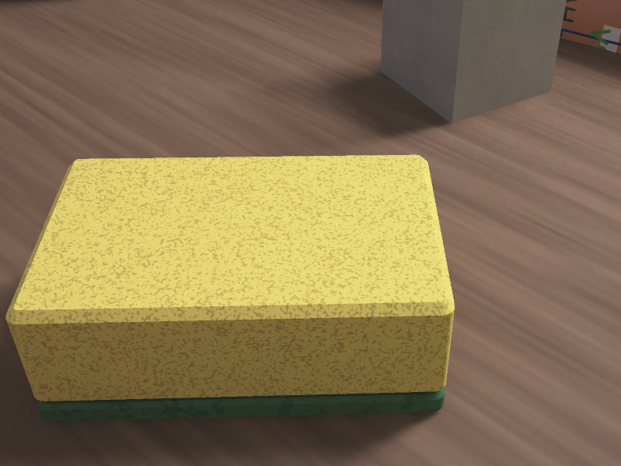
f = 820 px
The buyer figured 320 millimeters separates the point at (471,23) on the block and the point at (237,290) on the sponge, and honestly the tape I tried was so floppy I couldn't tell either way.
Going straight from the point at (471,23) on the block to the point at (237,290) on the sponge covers 143 millimeters.
